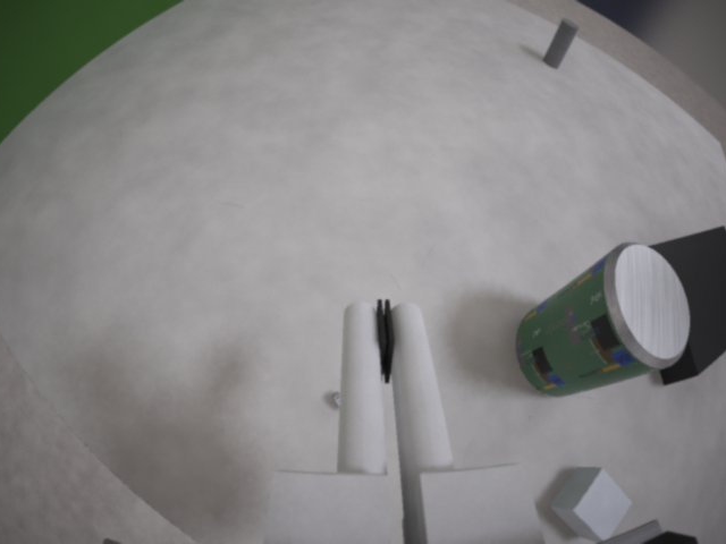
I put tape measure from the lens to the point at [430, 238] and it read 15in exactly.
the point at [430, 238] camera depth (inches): 15
